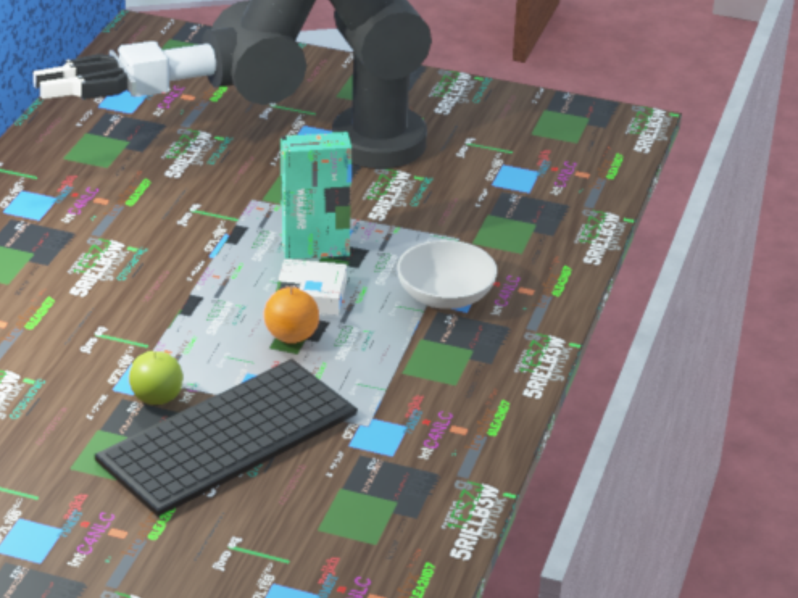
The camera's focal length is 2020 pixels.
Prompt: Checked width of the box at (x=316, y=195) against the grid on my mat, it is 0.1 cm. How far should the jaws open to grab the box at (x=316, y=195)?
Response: 0.1 cm can't be right. It looks like about 0.1 meters.

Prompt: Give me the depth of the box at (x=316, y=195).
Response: Approximately 2.7 meters

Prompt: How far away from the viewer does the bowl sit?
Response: Approximately 2.7 meters

